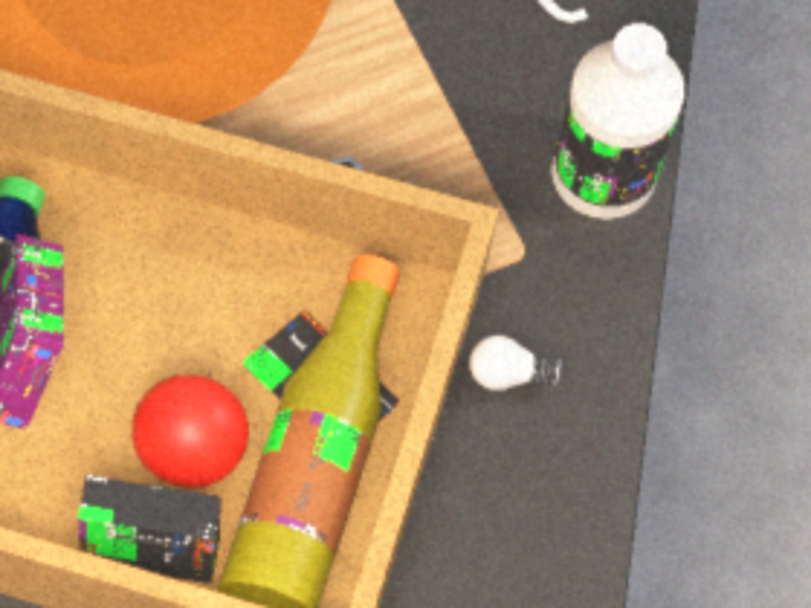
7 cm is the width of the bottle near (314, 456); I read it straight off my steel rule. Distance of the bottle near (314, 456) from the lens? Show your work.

True span = 7.0 cm (as stated)
Edge pixels: (277, 418), (368, 448)
Span in pixels = sqrt((368 - 277)^2 + (448 - 418)^2) = 96 px
Focal length ≈ 3060 px
Depth = focal length * true span / span in pixels = 3060 * 7.0 / 96 = 223.1 cm
